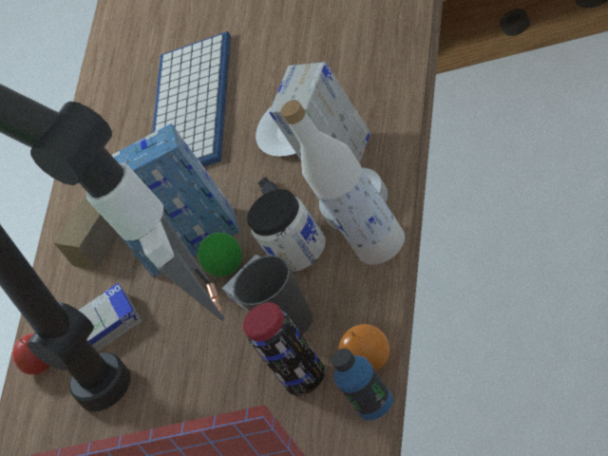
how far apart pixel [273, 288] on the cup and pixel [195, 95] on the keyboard approx. 55 cm
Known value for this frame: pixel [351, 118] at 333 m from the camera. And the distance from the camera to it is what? About 333 cm, going by the photo. Is 333 m a typo?
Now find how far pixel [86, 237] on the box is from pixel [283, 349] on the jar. approx. 55 cm
